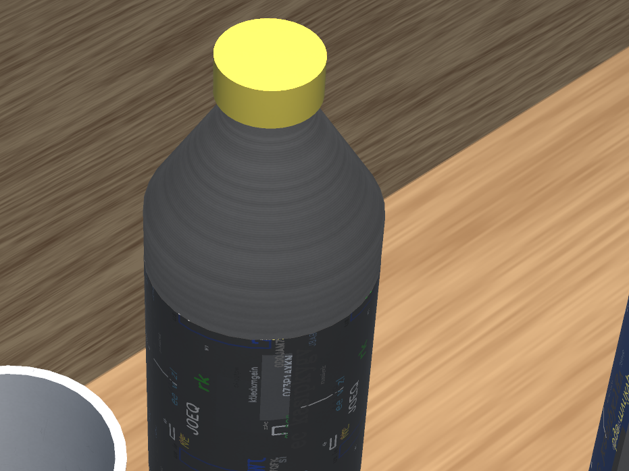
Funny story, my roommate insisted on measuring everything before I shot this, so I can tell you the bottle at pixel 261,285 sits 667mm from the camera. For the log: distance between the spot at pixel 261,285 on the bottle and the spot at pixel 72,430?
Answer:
81mm
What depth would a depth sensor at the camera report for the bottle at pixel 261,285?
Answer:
667mm
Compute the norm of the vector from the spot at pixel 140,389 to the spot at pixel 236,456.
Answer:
125mm
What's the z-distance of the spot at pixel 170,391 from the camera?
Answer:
725mm
